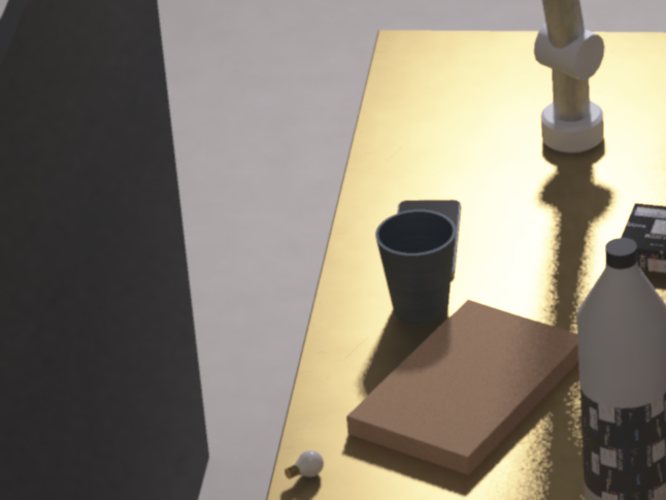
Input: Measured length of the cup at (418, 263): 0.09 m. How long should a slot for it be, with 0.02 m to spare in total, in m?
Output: 0.11
